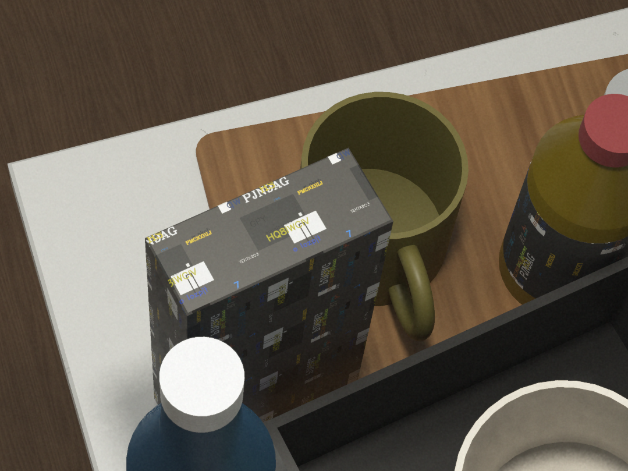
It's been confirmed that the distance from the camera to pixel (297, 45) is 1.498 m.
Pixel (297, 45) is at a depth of 1.498 m.
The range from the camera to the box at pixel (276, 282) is 0.547 m.
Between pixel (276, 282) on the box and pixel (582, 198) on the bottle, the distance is 0.131 m.
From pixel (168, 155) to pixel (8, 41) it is 0.8 m.
